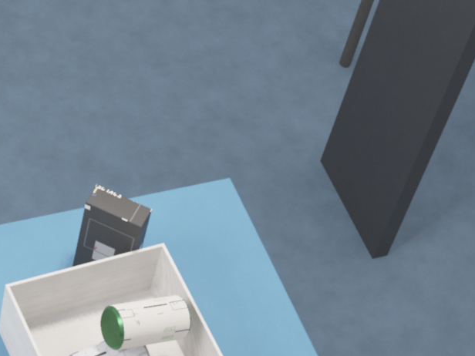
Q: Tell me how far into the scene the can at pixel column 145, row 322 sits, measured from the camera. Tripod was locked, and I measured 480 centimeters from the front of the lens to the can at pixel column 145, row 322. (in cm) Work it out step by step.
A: Depth = 480.0 cm, as given
No estimate is needed, so the answer is 480.0 cm.
